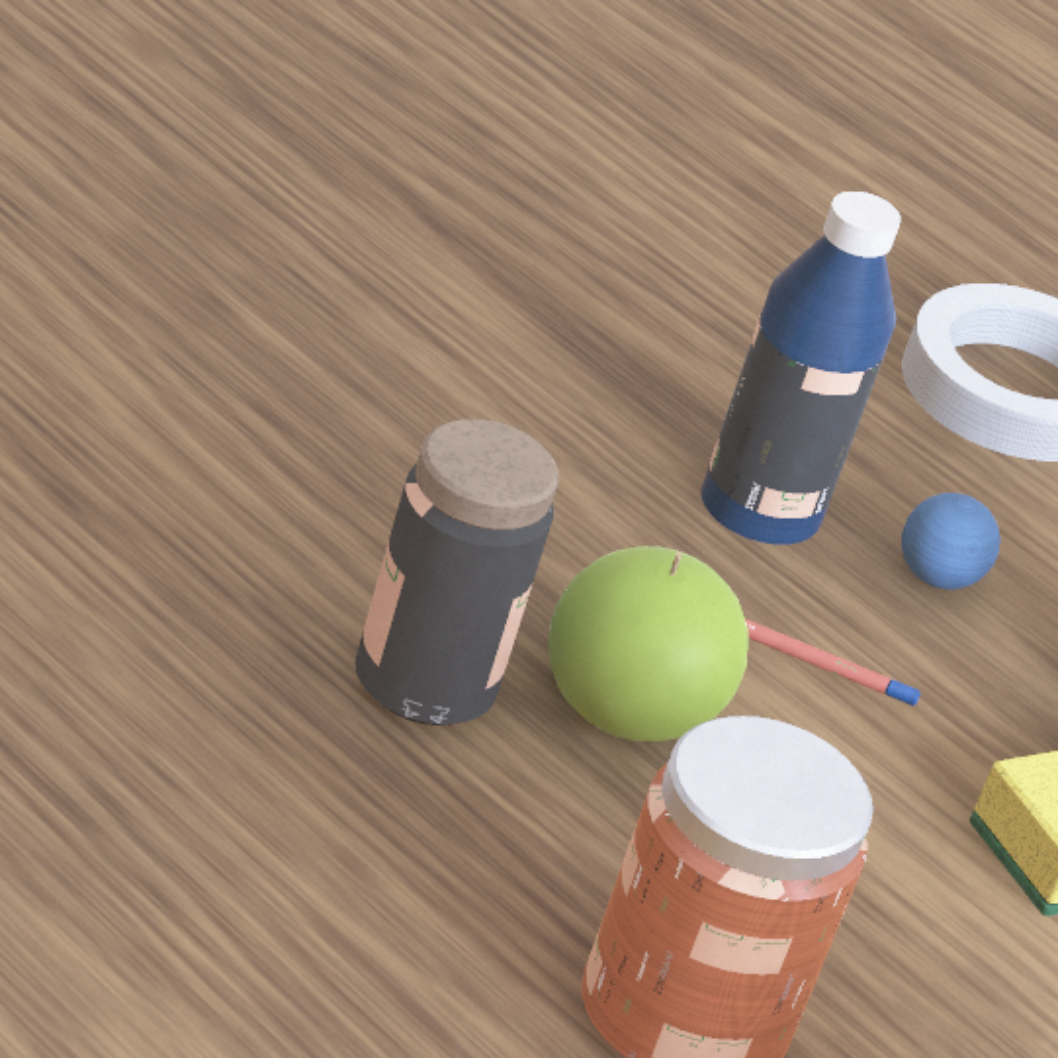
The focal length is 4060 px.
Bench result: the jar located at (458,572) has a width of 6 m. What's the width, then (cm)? It looks closer to 6 cm, so I'd double-check that 6 m.
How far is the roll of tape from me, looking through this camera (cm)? approximately 188 cm
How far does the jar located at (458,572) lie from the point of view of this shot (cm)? approximately 161 cm
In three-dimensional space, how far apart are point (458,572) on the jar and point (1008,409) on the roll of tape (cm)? approximately 39 cm
